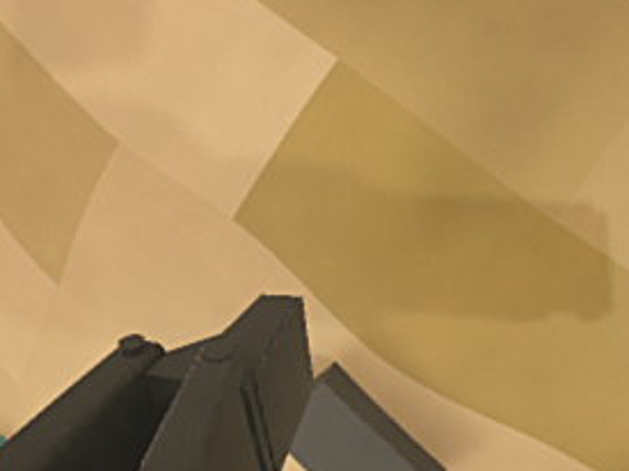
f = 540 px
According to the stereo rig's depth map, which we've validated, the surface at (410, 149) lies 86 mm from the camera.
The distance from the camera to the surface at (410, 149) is 86 mm.
